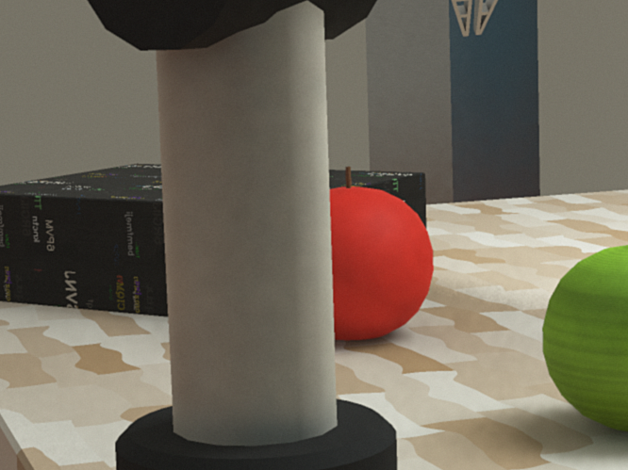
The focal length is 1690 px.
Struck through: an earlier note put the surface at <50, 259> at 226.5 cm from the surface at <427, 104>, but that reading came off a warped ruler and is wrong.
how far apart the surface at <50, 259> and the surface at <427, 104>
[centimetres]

134.2

